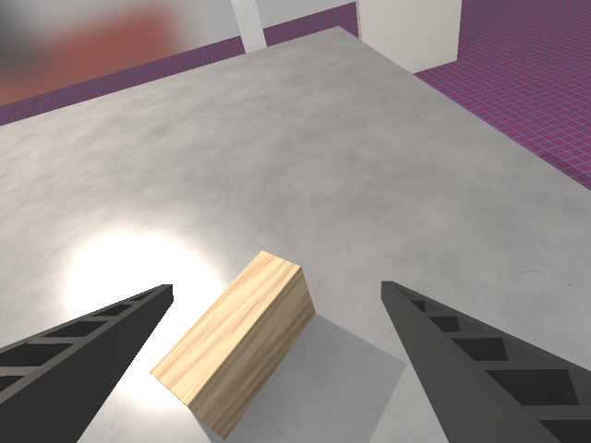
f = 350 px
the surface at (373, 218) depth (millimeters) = 285
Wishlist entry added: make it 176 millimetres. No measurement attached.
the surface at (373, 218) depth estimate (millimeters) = 285
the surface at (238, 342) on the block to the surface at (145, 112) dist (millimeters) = 548
